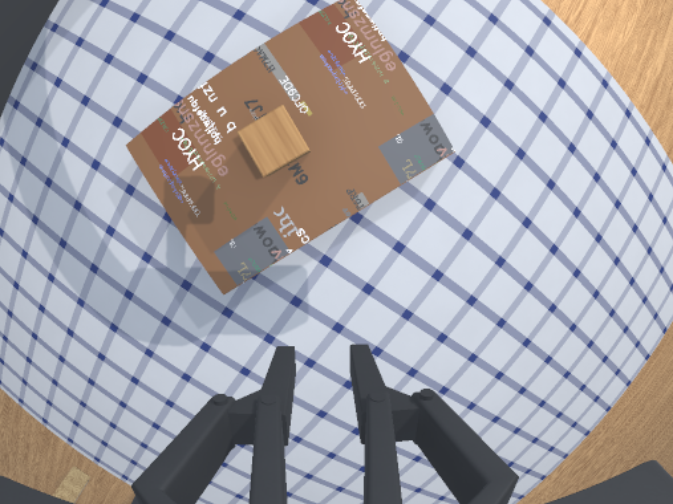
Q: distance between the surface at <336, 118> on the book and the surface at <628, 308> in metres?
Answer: about 0.431 meters
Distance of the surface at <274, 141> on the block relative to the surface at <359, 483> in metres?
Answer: about 0.414 meters
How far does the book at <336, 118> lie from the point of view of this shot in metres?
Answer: about 0.276 meters
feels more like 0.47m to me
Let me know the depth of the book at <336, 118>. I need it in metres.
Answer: about 0.276 meters
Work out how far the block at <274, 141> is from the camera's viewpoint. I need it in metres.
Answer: about 0.242 meters
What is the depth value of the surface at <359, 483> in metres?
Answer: about 0.404 meters
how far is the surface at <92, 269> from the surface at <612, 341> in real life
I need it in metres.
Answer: about 0.63 meters
